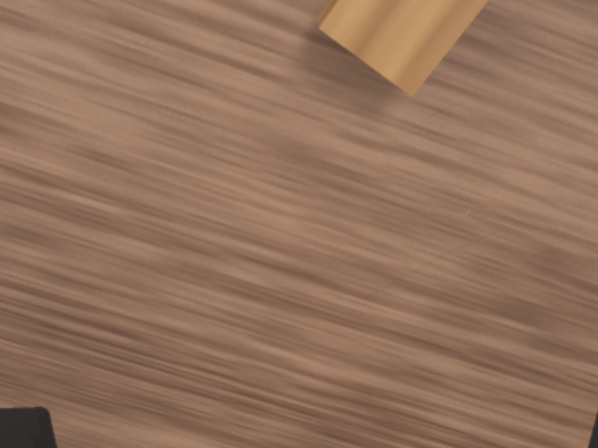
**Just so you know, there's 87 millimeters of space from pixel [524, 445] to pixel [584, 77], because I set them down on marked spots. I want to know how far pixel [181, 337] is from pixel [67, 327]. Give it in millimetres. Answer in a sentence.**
I get 26 millimeters.

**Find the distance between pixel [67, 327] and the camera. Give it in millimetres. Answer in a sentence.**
The camera is 156 millimeters from pixel [67, 327].

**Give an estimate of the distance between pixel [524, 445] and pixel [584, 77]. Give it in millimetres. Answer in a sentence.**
I'll go with the given 87 millimeters.

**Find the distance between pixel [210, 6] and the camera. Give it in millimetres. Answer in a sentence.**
The depth is 129 millimeters.

